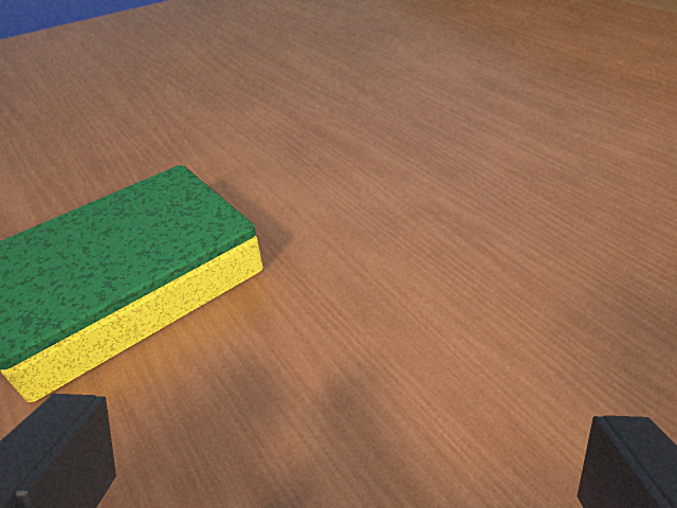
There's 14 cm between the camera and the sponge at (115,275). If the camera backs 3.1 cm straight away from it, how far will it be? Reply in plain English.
Going by the figure you gave, it's 17.1 cm.
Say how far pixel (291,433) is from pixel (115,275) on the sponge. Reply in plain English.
Straight line: 6.4 cm.
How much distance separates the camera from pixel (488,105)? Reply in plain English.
24.4 cm.
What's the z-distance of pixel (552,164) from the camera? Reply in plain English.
Depth: 20.5 cm.
